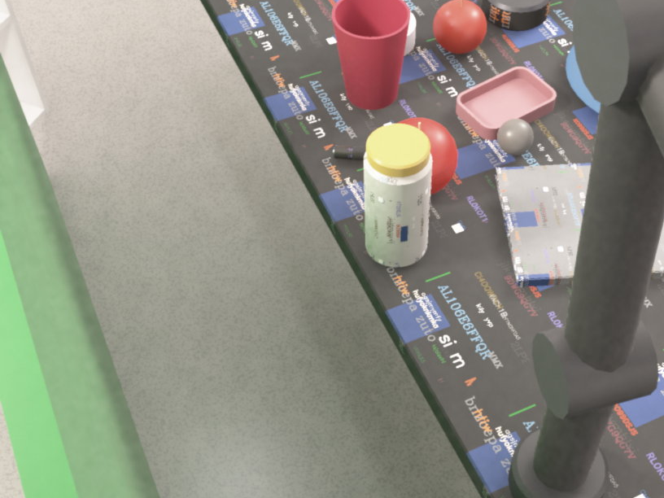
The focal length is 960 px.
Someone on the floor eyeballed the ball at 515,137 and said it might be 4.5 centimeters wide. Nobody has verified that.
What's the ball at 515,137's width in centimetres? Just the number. 3.8
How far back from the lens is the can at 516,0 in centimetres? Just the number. 117.6
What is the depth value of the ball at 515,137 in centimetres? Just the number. 102.8
